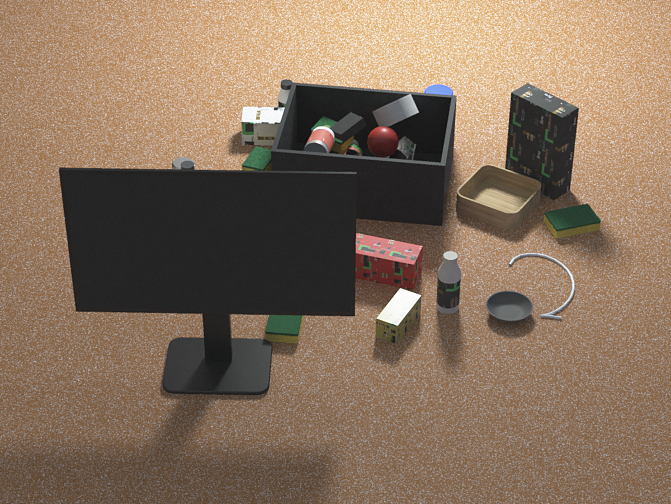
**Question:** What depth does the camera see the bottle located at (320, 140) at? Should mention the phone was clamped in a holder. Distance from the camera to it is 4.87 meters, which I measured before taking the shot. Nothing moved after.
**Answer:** 4.87 meters

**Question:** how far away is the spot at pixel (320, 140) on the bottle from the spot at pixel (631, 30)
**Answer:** About 1.48 meters

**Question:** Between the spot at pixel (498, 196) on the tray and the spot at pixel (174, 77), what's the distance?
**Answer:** About 1.24 meters

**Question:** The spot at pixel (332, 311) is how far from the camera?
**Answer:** About 4.24 meters

